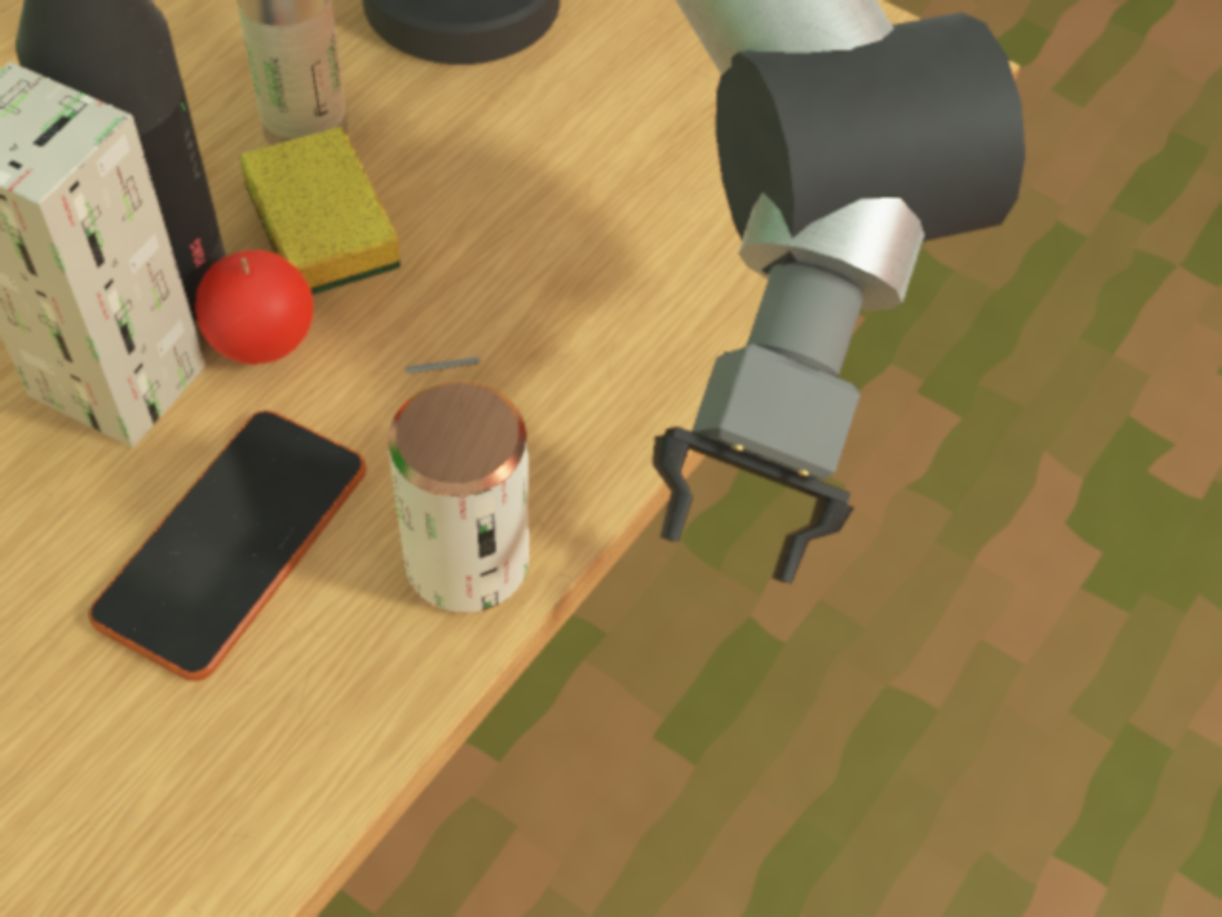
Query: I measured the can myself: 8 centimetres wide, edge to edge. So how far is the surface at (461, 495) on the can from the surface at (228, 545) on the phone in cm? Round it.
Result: 22 centimetres
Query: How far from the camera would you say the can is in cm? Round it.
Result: 90 centimetres
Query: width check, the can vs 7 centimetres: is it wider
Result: yes
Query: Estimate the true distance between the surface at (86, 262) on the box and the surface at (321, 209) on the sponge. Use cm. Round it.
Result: 26 centimetres
